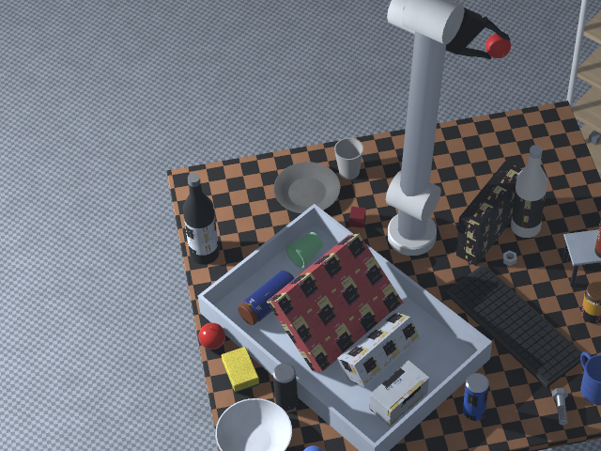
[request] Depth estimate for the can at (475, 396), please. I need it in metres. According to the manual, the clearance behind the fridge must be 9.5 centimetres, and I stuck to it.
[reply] 3.43 meters
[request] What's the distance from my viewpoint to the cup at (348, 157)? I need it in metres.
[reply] 3.99 meters
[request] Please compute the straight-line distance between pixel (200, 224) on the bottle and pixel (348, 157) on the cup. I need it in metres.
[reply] 0.51 meters
